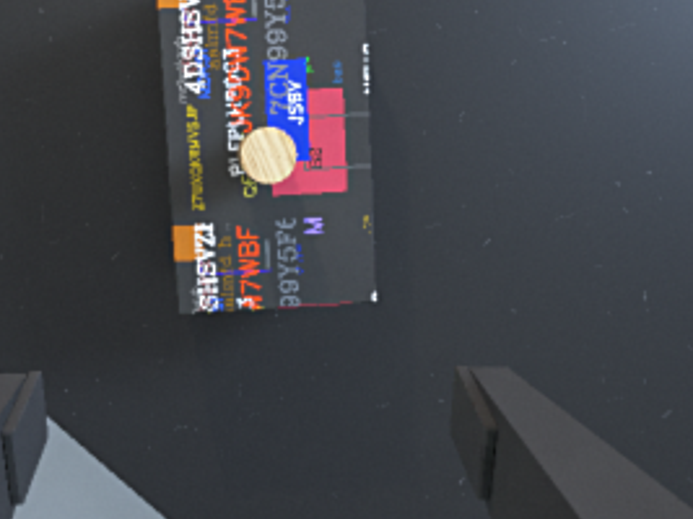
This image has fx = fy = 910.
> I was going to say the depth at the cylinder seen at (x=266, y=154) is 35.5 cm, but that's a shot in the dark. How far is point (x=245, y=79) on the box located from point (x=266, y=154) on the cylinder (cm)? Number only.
6.2
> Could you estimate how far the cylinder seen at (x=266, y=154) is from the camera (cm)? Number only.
39.4
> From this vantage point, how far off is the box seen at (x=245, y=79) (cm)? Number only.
43.7
